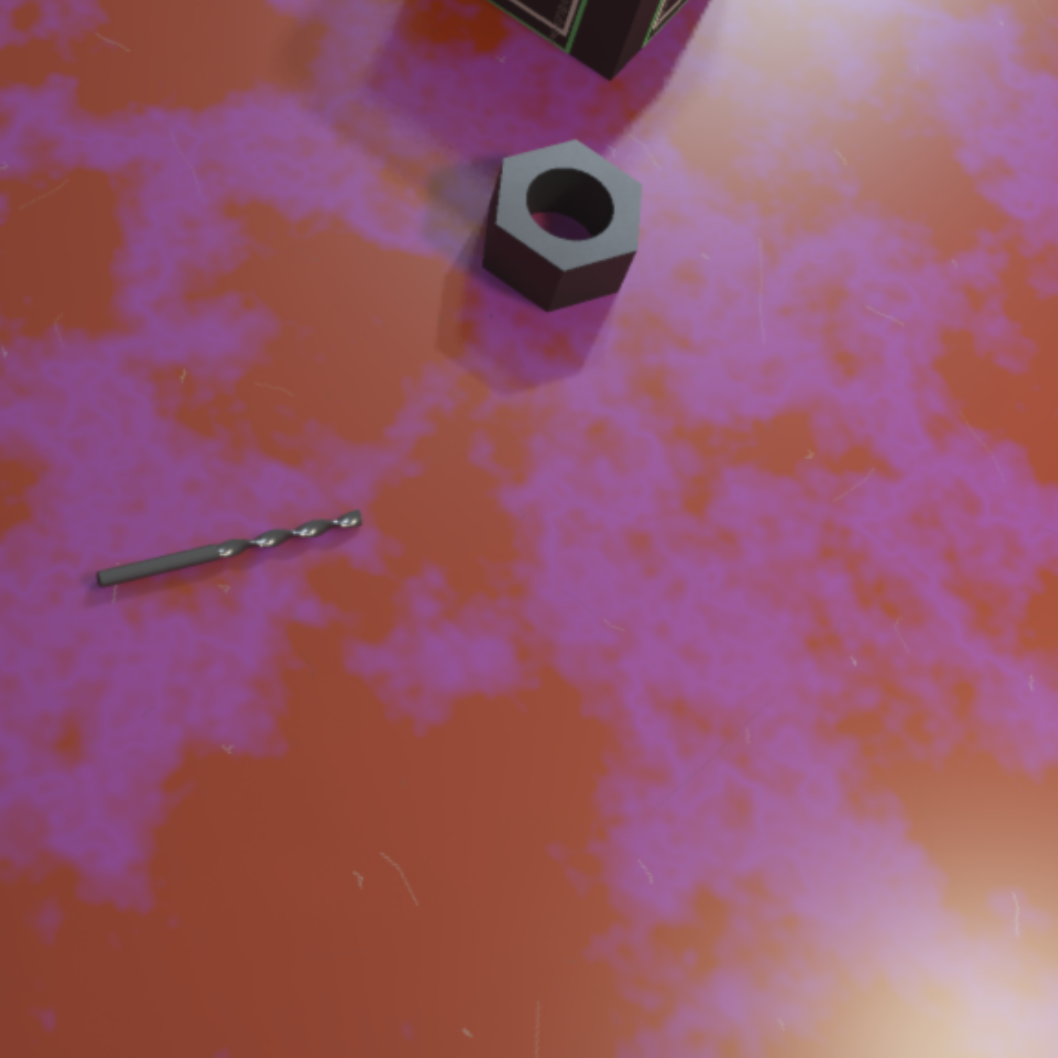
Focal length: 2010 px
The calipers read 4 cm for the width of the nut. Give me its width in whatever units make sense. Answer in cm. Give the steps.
Physical size = 4.0 cm (given)
Answer: 4.0 cm
